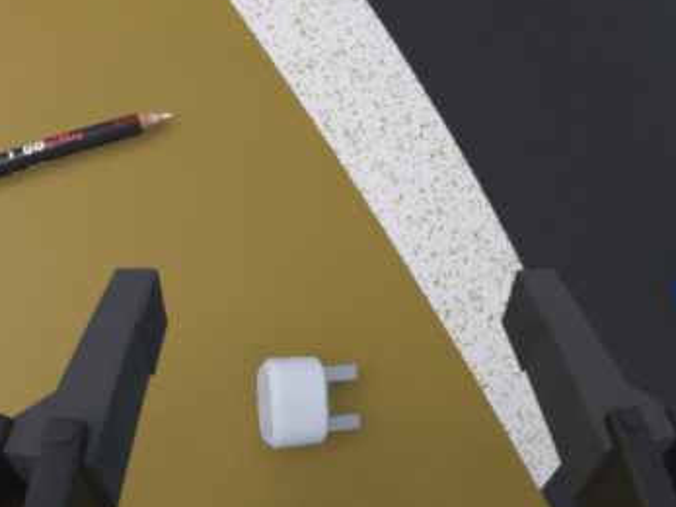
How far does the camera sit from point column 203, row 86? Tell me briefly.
Maybe 23.9 centimetres.
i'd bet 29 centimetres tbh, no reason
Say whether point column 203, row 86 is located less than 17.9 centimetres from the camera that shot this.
Nope.
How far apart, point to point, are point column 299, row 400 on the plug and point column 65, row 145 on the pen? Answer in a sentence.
It's about 14.2 centimetres.
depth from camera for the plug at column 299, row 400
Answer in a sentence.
It's 20.7 centimetres away.
